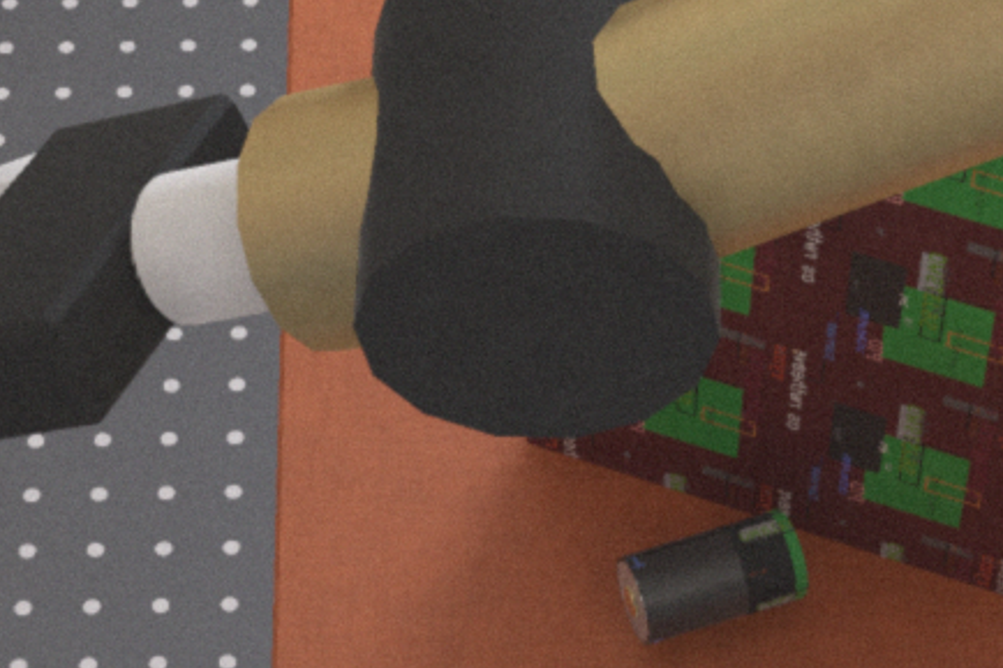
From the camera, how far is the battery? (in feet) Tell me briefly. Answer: 4.2 ft from the camera.
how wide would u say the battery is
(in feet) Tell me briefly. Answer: Roughly 0.1 ft.
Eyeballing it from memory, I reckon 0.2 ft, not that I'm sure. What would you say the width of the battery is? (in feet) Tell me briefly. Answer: I'd say 0.1 ft.
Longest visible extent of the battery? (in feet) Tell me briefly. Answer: around 0.2 ft
